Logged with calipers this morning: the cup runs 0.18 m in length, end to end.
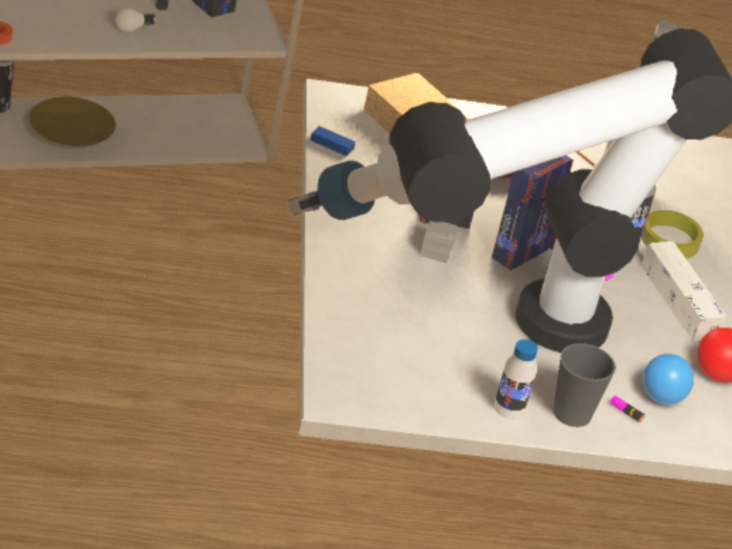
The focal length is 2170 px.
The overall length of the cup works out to 0.18 m.
